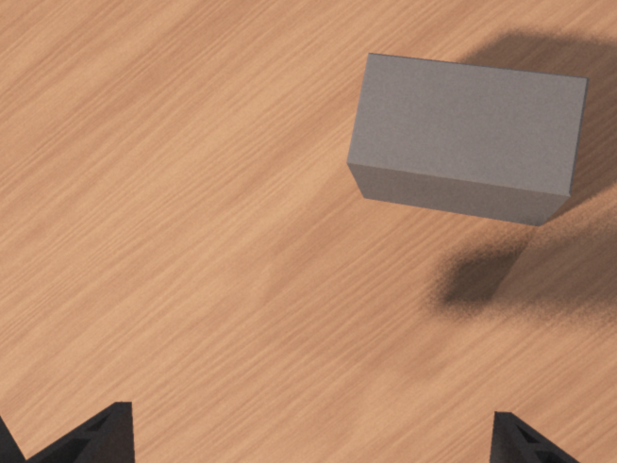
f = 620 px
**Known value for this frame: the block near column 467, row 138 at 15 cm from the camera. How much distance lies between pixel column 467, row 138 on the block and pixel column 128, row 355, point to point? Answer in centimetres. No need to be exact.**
As the crow flies, pixel column 467, row 138 on the block to pixel column 128, row 355 is 13 cm.

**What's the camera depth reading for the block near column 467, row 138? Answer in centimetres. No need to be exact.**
The camera sees the block near column 467, row 138 at a depth of 15 cm.

